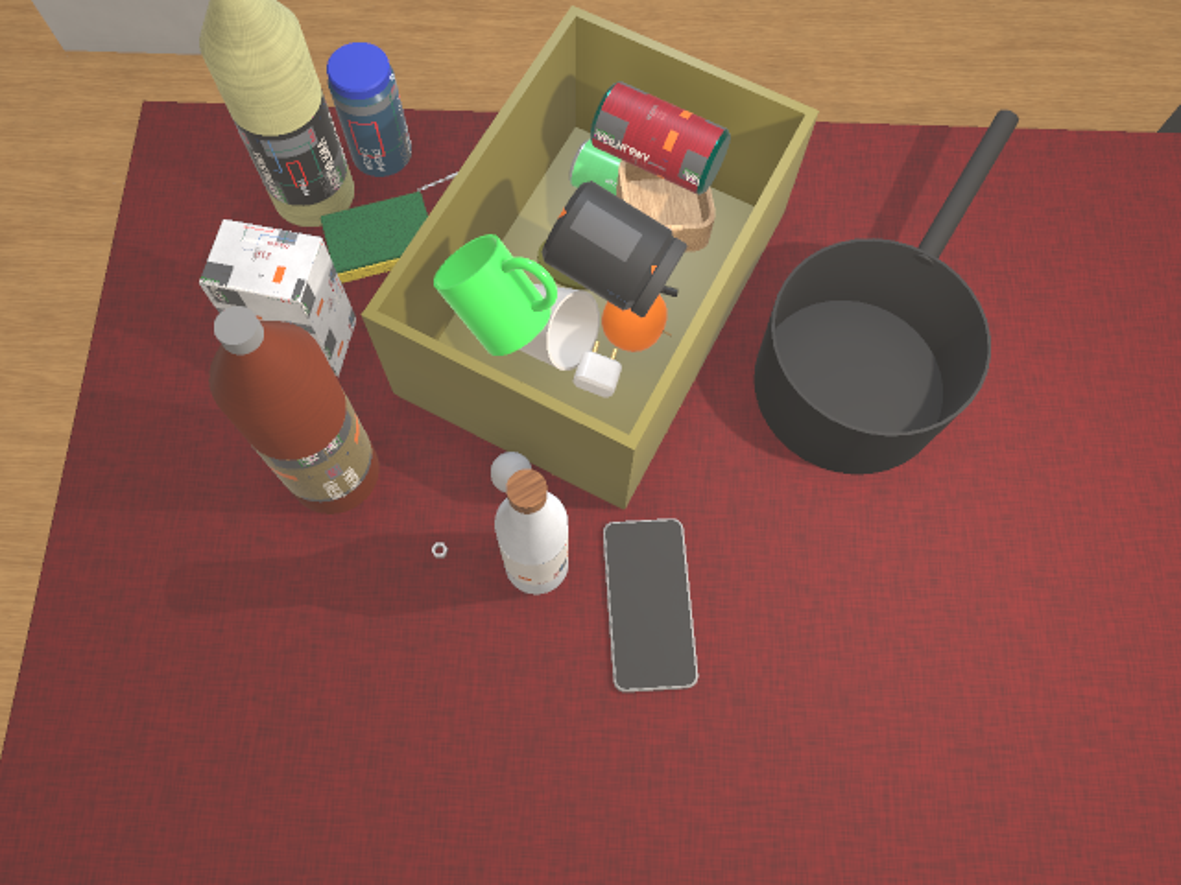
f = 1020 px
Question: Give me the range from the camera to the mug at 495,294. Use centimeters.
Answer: Roughly 87.8 cm from the viewpoint.

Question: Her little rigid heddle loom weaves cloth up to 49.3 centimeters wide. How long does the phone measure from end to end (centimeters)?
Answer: I'd put the phone at 15.9 cm.

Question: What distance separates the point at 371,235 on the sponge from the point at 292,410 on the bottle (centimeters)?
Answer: The distance is about 35.3 cm.

